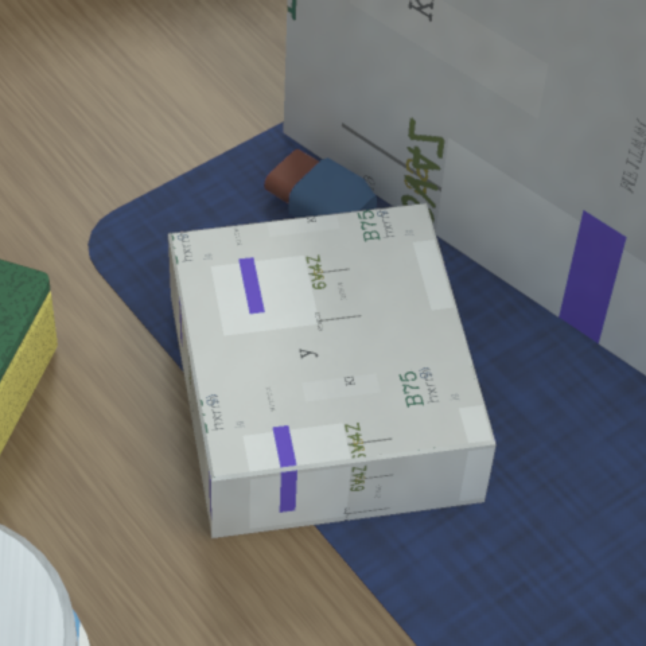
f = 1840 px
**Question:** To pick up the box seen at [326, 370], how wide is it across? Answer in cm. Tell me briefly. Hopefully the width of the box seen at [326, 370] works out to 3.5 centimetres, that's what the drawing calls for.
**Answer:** My estimate is 7.1 centimetres.

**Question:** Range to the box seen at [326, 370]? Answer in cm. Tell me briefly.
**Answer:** Looks like 45.8 centimetres.

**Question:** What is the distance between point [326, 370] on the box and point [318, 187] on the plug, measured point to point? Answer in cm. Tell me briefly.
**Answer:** My estimate is 7.6 centimetres.

